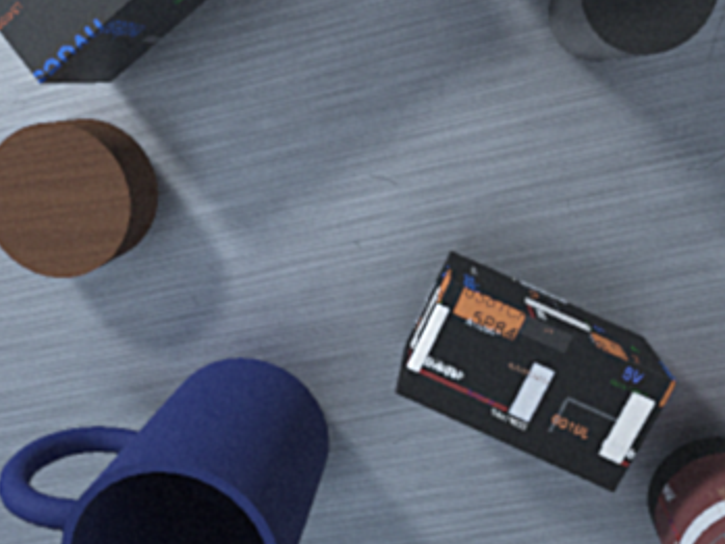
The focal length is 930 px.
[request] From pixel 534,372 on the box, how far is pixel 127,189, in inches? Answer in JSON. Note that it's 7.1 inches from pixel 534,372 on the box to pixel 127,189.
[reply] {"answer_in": 7.1}
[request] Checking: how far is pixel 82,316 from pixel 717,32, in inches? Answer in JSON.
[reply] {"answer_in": 12}
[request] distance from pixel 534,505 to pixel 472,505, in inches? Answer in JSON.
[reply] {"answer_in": 1.1}
